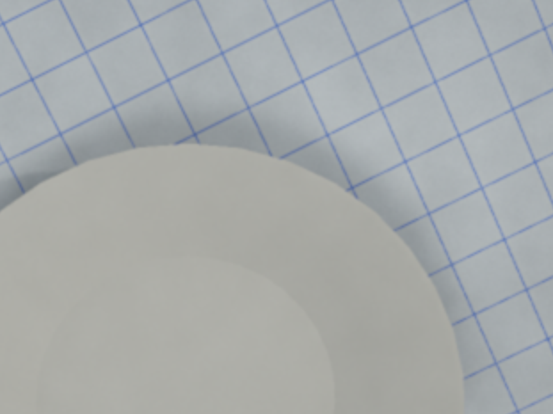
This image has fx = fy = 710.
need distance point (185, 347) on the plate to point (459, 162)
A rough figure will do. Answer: roughly 12 cm
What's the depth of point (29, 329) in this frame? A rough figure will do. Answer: roughly 25 cm
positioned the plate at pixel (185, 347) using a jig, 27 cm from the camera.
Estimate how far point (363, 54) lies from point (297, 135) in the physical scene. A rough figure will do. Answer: roughly 4 cm
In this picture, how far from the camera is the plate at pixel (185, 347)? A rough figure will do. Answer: 27 cm
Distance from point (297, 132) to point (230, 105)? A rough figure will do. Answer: roughly 3 cm
